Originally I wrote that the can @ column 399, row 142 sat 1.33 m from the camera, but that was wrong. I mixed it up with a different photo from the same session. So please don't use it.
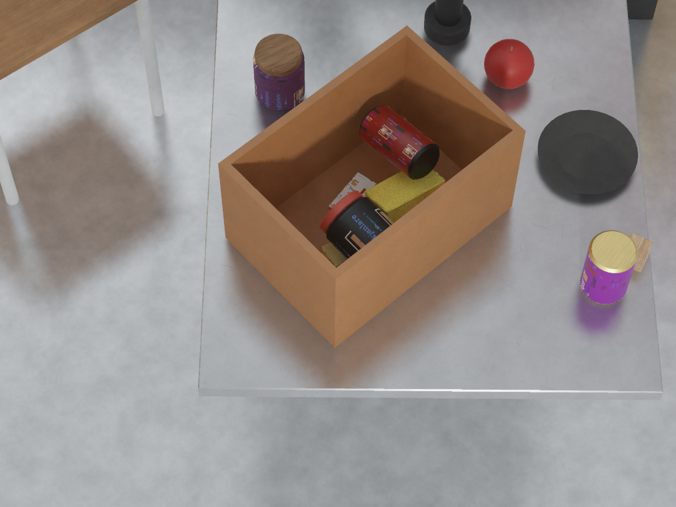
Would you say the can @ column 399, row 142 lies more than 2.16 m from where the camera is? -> yes
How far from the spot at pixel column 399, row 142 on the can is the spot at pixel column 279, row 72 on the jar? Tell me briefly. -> Close to 0.24 m.
